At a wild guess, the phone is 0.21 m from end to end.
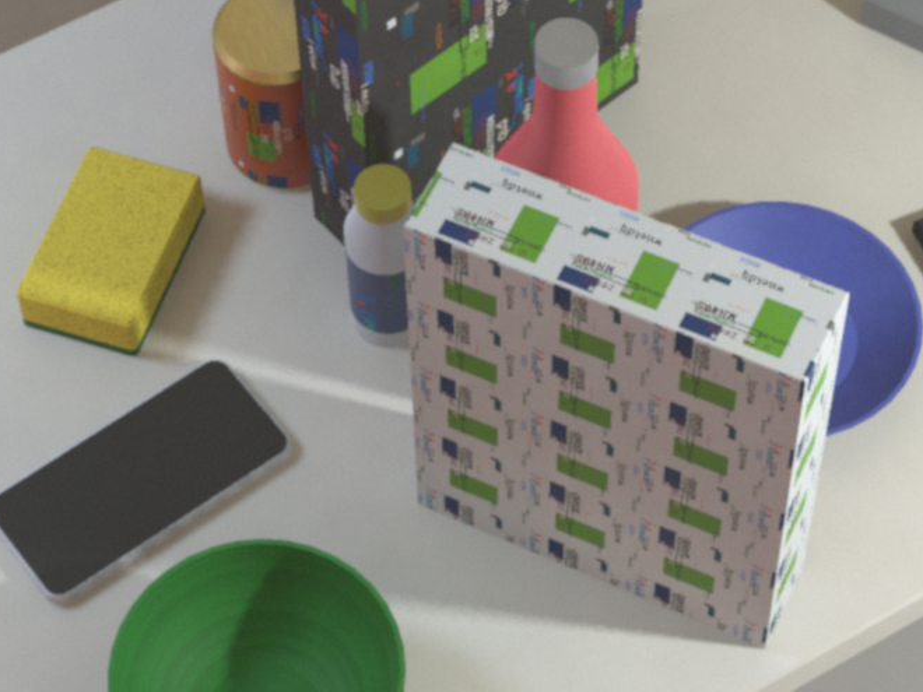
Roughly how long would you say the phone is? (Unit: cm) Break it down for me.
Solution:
Distance from the camera ≈ 161.3 cm
Endpoints: (17, 558), (258, 400)
Apparent size = √((258 - 17)² + (558 - 400)²) = 288 px
Focal length ≈ 2990 px
Real size = distance from the camera · apparent size / focal length = 161.3 · 288 / 2990 = 15.5 cm
